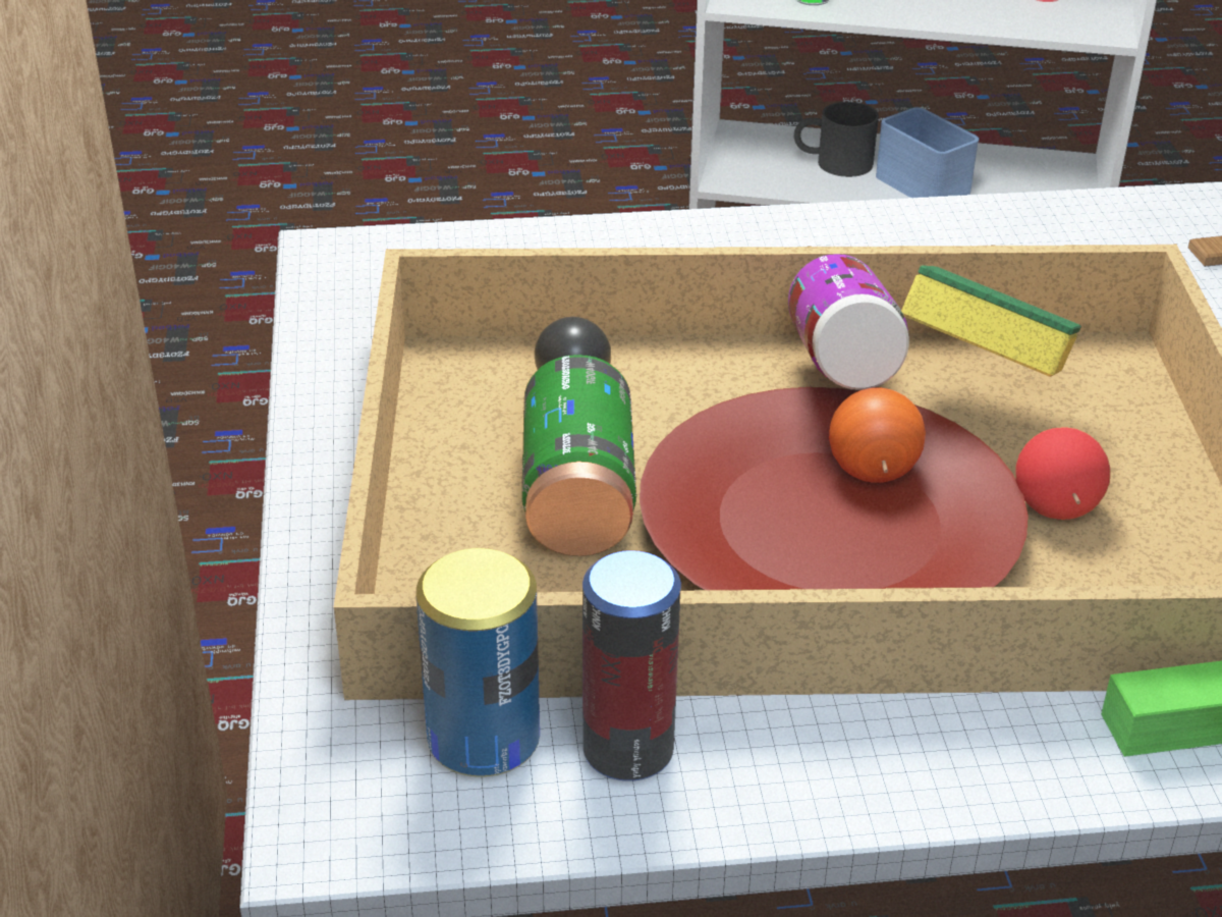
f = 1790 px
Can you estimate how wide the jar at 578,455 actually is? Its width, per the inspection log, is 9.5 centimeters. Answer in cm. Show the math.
True size = 9.5 cm, as given
There's nothing to calculate: the width is 9.5 cm.
